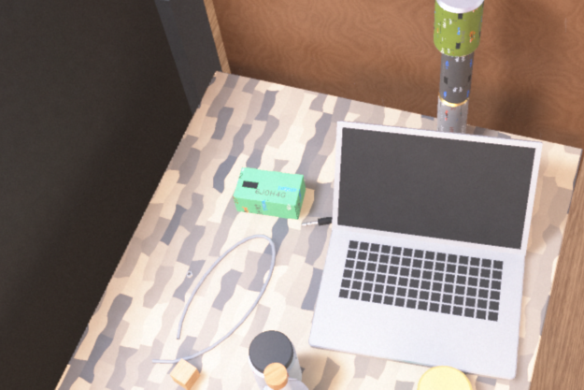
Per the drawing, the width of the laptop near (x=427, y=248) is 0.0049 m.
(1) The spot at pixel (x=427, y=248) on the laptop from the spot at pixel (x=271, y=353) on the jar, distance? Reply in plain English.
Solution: roughly 0.36 m
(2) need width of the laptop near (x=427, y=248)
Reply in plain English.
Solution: About 0.33 m, going by the photo. Is 0.0049 m a typo?
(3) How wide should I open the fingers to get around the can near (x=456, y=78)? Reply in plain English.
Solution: Around 0.05 m across.
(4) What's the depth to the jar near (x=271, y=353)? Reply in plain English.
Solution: It's roughly 1.33 m from the lens.
